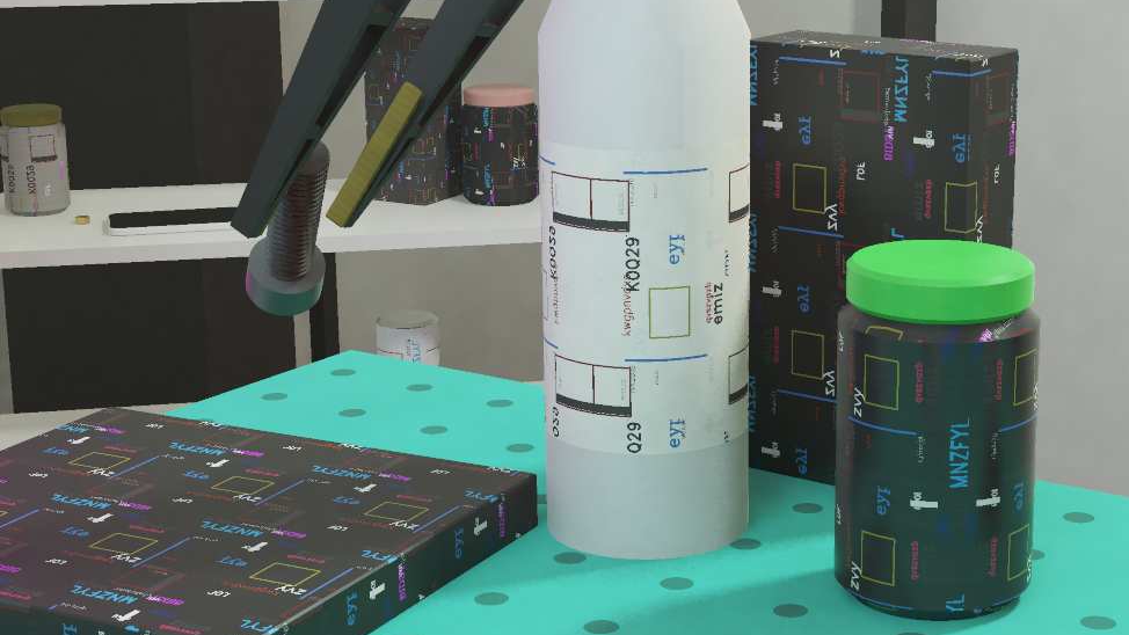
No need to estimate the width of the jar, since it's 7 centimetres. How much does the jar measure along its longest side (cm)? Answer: 13.5
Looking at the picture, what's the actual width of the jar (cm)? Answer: 7
